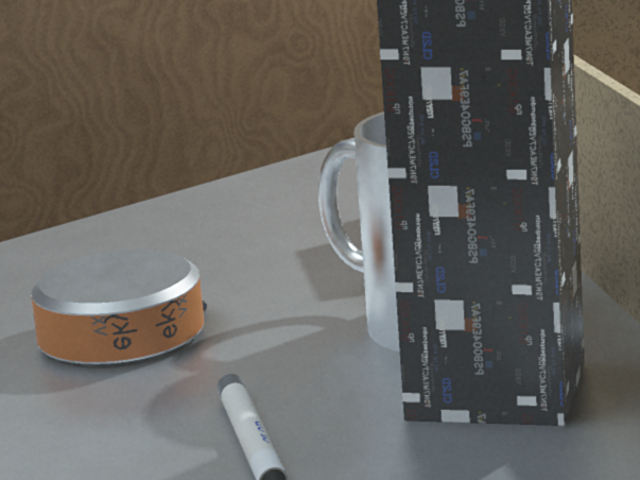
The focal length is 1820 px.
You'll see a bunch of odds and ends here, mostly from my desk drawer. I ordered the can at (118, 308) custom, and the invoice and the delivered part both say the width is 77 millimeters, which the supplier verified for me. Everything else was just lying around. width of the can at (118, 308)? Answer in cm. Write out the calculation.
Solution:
Real span ≈ 7.7 cm (as stated)
Answer: 7.7 cm
